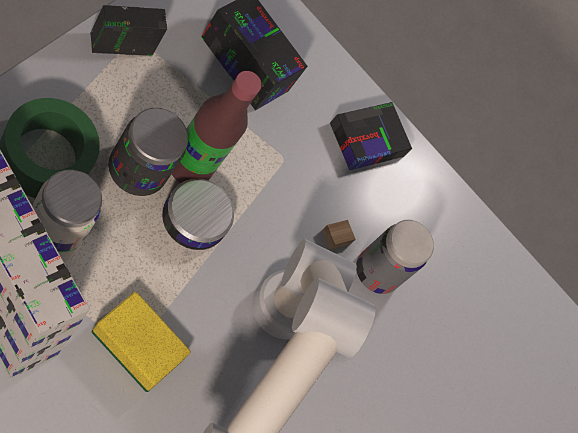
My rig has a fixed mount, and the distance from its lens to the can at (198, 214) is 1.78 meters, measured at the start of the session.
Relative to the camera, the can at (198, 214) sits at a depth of 1.78 meters.
